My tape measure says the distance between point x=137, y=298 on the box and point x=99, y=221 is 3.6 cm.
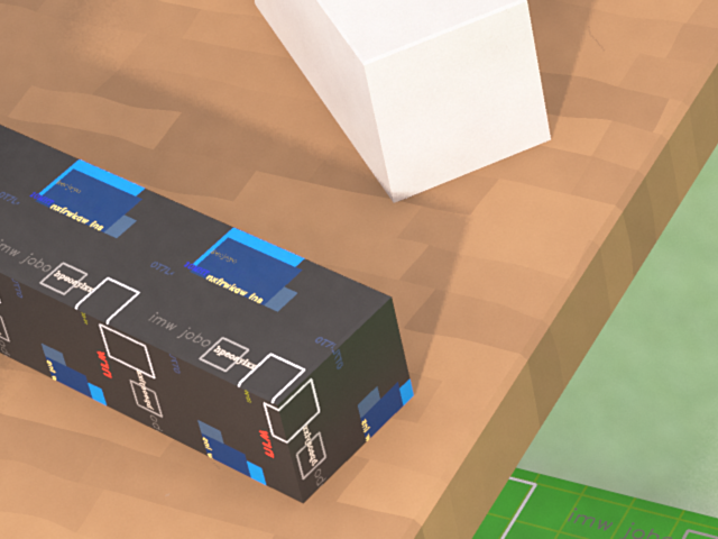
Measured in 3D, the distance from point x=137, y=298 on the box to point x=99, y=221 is 3.6 cm.
